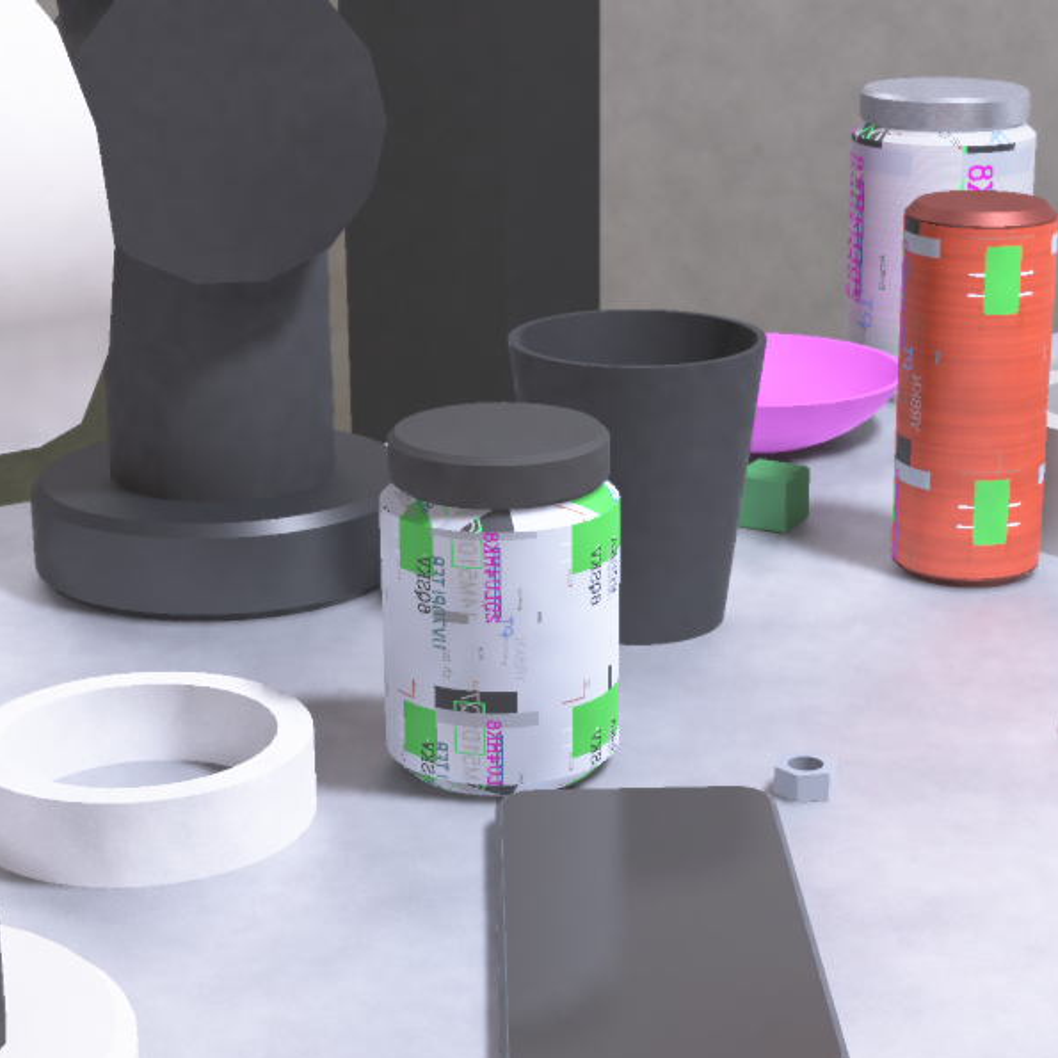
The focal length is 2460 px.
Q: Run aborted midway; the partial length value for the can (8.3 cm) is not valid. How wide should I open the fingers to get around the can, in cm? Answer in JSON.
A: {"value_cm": 5.2}
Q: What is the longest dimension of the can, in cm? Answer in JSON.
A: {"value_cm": 13.8}
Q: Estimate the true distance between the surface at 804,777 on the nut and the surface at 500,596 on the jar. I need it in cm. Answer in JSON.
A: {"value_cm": 10.1}
